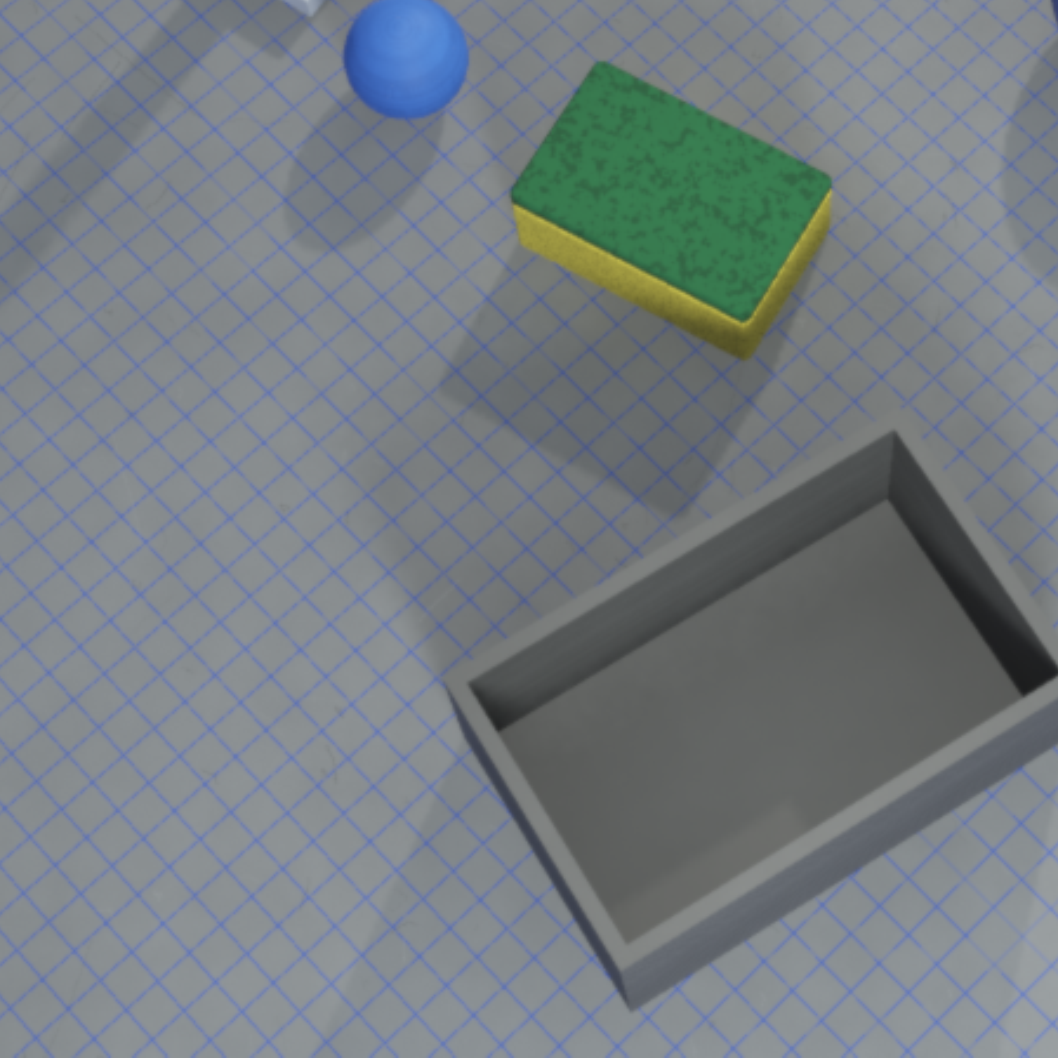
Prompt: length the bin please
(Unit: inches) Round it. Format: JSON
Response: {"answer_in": 7}

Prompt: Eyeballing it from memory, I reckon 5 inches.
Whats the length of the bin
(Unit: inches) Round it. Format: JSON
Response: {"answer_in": 7}

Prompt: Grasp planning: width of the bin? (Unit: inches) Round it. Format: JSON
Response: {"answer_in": 5}

